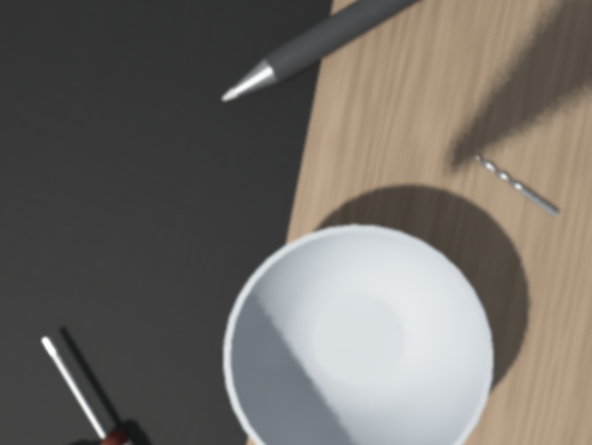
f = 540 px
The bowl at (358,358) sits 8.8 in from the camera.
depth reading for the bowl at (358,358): 8.8 in
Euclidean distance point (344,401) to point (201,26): 6.7 in
